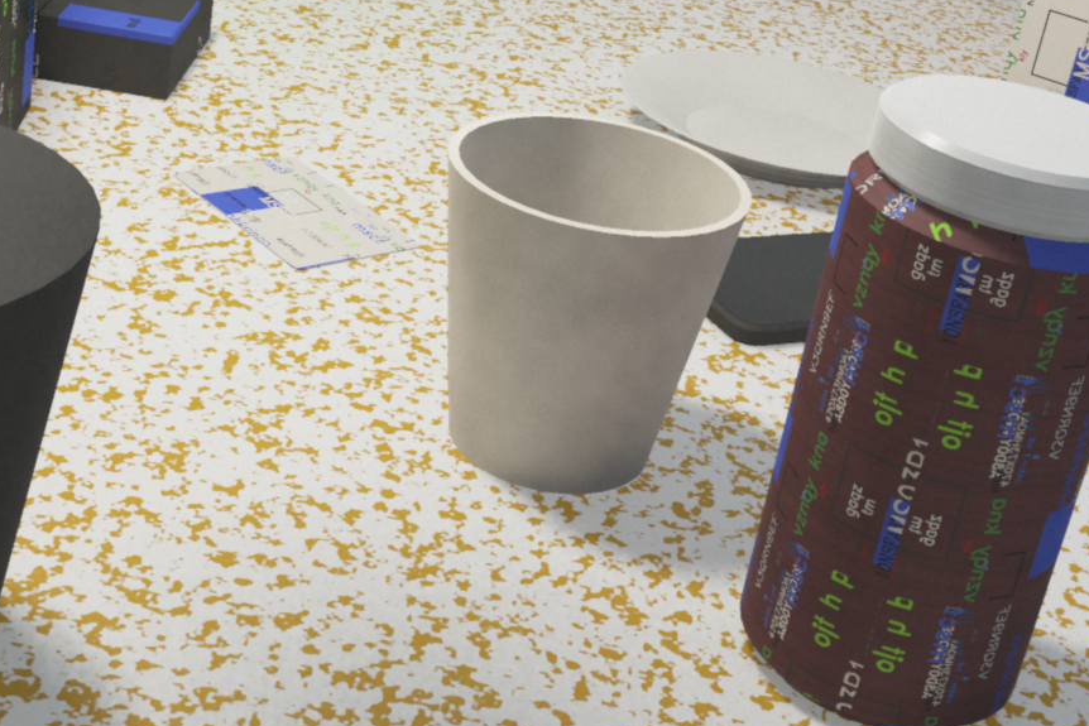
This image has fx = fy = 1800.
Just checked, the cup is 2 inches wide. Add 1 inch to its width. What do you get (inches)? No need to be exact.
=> 3 inches
